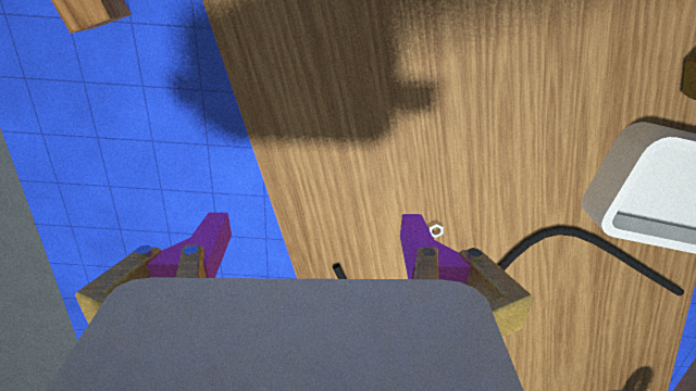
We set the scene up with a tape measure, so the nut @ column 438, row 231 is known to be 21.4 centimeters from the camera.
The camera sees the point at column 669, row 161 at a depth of 19.2 centimeters.
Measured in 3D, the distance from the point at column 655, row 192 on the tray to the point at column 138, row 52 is 25.1 centimeters.
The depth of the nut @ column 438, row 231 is 21.4 centimeters.
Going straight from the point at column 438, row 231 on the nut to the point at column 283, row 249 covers 8.5 centimeters.
